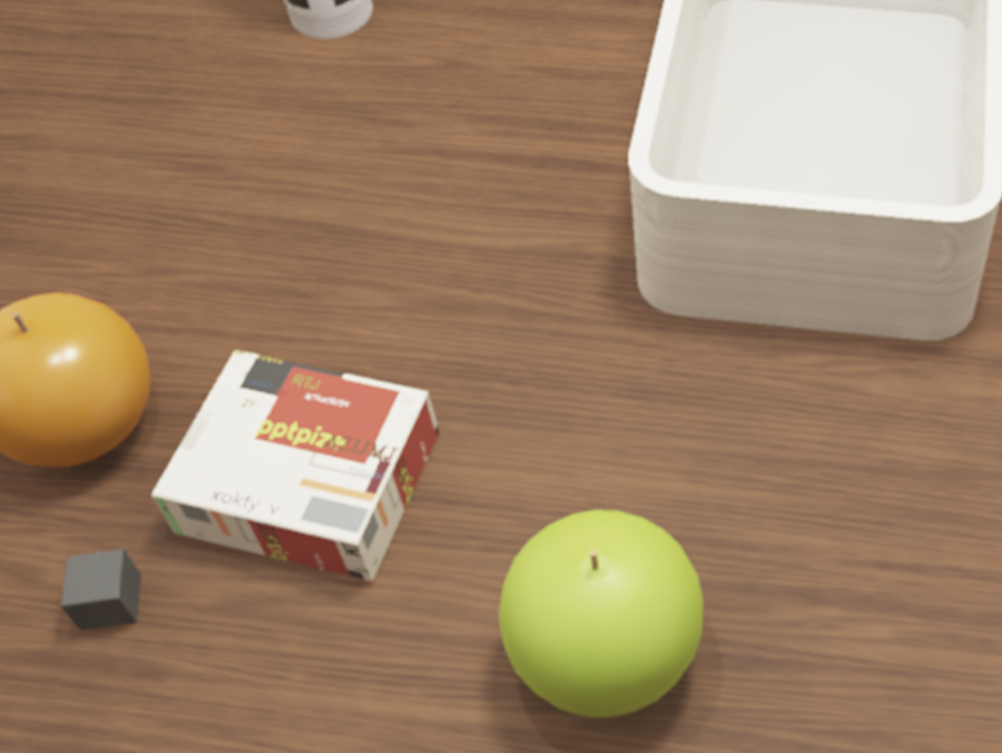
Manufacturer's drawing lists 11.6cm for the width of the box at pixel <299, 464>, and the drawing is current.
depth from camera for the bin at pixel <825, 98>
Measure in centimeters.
90.4 cm
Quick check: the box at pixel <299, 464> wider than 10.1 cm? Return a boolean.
True
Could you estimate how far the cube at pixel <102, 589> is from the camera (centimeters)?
67.6 cm
